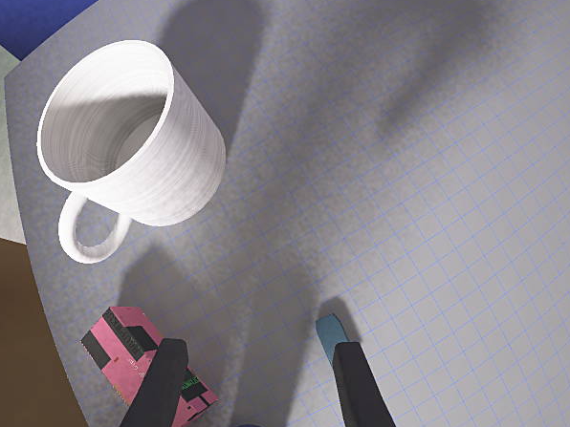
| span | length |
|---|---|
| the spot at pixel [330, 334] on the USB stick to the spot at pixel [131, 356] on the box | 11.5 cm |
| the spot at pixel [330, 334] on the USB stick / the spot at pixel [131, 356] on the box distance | 11.5 cm. |
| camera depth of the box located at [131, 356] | 18.4 cm. |
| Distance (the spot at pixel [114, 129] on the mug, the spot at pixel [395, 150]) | 19.8 cm. |
